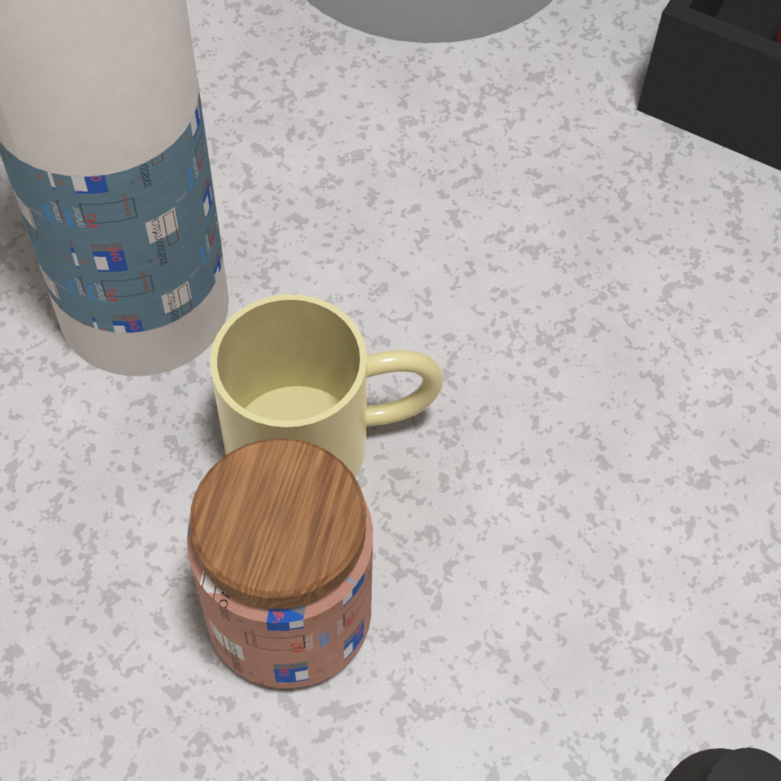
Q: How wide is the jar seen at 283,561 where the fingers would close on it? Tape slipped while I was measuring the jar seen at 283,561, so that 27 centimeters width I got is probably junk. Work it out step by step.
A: Depth ~ 53.0 cm
Edge pixels: (190, 563), (372, 563)
Apparent size = 372 - 190 = 182 px
Focal length ~ 1340 px
True size = depth * apparent size / focal length = 53.0 * 182 / 1340 = 7.2 cm
